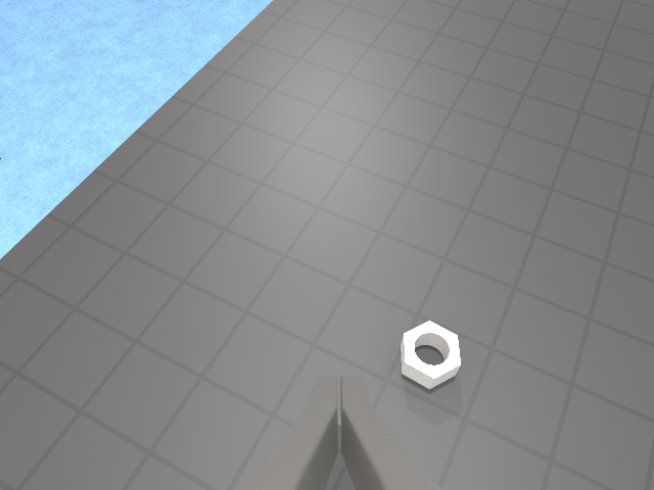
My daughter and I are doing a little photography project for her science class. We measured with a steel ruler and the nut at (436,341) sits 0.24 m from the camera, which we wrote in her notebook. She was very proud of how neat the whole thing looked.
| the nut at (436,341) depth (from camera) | 0.24 m |
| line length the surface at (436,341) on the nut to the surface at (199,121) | 0.193 m |
